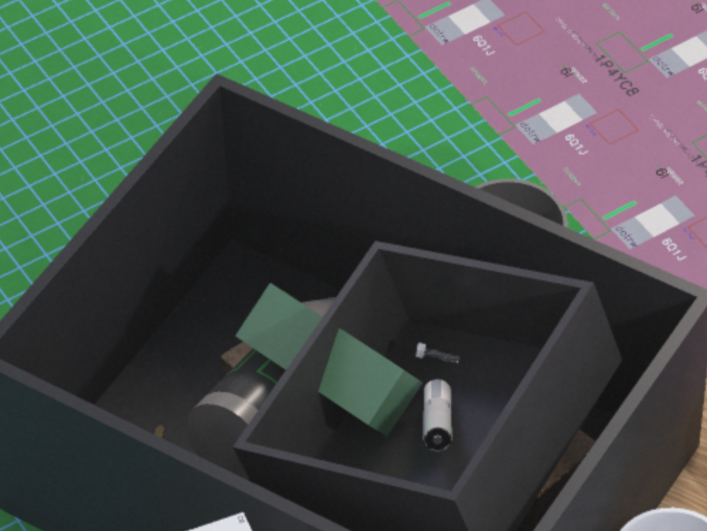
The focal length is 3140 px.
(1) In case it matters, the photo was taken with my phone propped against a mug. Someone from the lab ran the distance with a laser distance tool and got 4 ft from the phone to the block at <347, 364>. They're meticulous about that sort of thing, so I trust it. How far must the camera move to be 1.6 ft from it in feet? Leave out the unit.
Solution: 2.4
